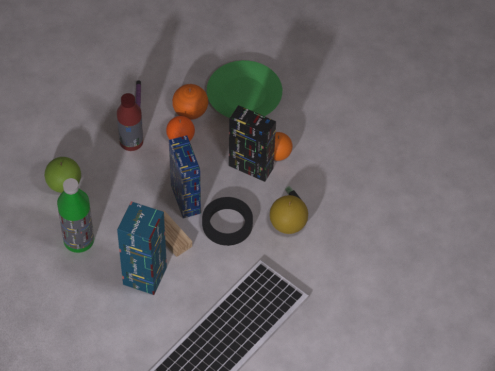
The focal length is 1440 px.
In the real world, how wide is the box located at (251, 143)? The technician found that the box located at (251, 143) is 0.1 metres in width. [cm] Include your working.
Real span ≈ 10.0 cm (given)
Answer: 10.0 cm
